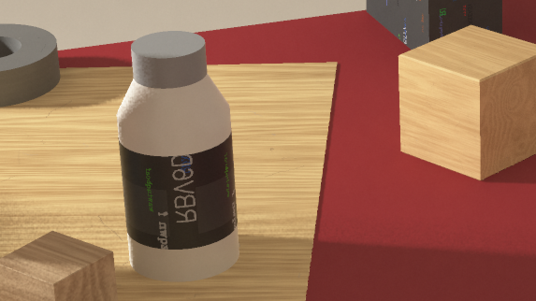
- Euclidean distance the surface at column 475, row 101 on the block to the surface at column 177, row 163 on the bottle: 6 inches
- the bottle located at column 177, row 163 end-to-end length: 4 inches
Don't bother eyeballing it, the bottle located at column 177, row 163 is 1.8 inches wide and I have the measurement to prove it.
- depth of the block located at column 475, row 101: 36.5 inches
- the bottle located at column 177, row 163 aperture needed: 1.8 inches
